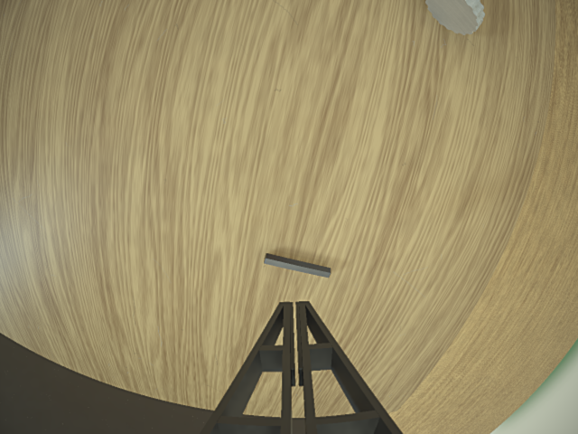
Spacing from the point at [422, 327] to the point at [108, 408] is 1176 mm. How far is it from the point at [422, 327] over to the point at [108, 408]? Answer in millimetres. 1176
